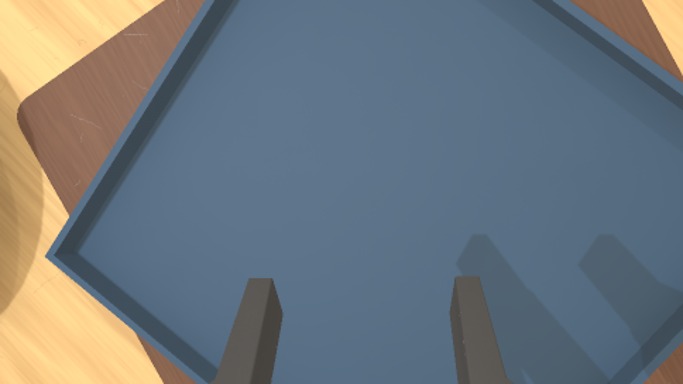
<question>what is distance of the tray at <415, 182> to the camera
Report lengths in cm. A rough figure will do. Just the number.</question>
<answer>23</answer>
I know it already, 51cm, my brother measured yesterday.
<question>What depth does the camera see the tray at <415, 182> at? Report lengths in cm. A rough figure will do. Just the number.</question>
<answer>51</answer>
